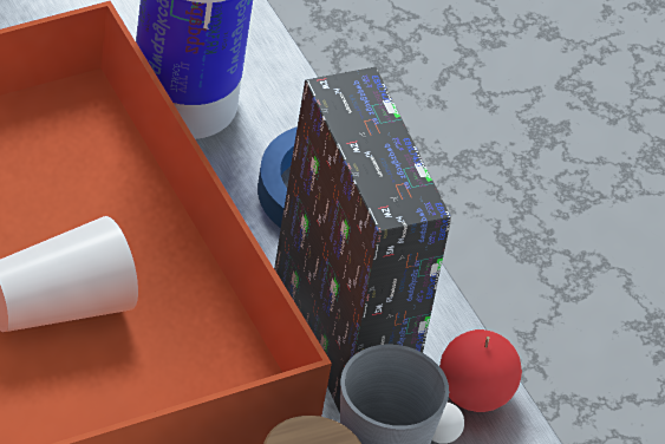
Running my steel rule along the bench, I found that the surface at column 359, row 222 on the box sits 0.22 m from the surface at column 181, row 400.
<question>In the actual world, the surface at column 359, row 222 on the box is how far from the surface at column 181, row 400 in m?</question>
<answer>0.22 m.</answer>
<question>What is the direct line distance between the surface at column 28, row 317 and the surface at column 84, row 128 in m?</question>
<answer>0.24 m.</answer>
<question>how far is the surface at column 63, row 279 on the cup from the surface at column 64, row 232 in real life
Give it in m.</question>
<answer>0.12 m.</answer>
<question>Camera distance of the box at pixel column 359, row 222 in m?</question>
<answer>2.71 m.</answer>
